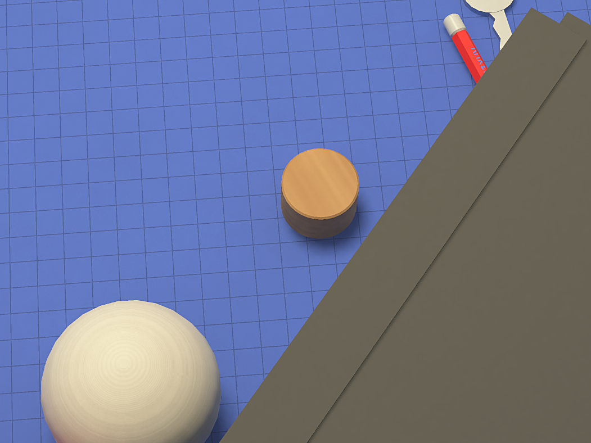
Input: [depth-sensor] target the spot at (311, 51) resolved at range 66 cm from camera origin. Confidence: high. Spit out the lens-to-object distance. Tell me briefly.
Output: The scene depth at the spot at (311, 51) is 66 cm.
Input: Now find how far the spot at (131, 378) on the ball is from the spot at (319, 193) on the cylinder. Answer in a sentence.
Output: Going straight from the spot at (319, 193) on the cylinder to the spot at (131, 378) on the ball covers 12 cm.
